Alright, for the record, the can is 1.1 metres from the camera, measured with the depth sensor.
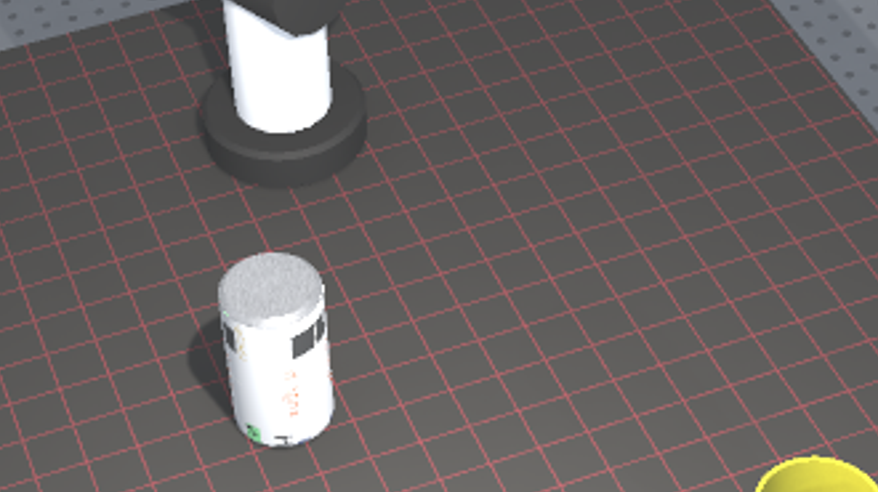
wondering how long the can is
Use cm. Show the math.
Depth = 110.0 cm (your figure)
Opposite edges: (266, 253), (286, 446)
Size in pixels = sqrt((286 - 266)^2 + (446 - 253)^2) = 194 px
Focal length ≈ 2260 px
Real size = depth * size in pixels / focal length = 110.0 * 194 / 2260 = 9.4 cm
